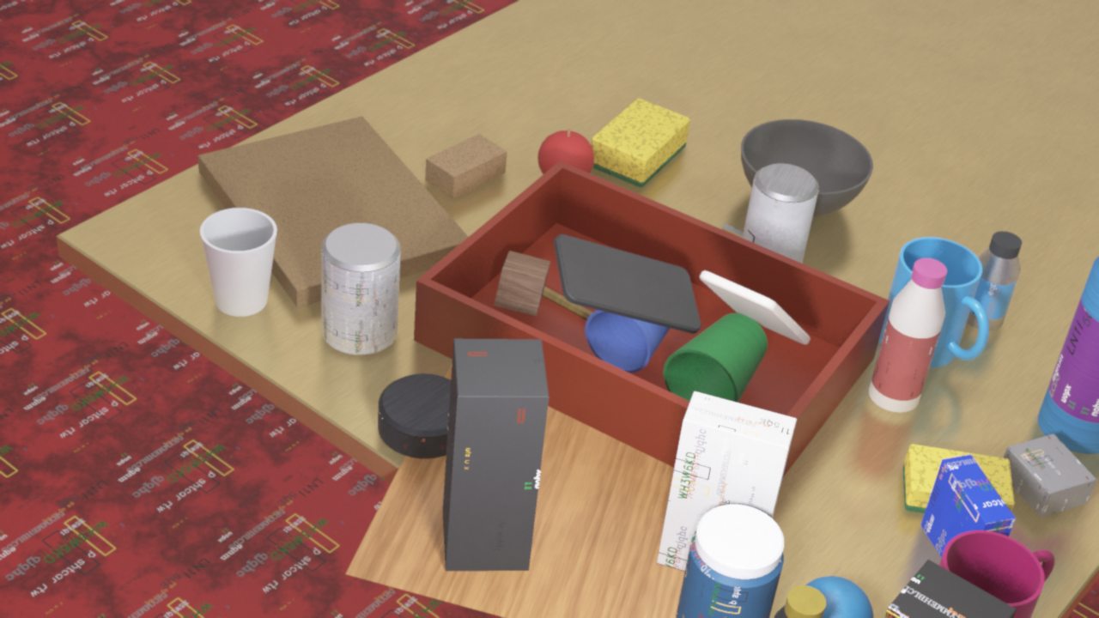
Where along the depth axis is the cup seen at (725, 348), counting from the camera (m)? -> 1.56
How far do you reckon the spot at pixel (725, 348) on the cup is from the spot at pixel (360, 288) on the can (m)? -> 0.34
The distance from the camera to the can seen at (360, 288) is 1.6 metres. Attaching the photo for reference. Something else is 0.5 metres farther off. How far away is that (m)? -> 2.1
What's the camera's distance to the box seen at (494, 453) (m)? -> 1.36
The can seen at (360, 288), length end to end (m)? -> 0.13
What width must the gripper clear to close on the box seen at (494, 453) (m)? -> 0.08
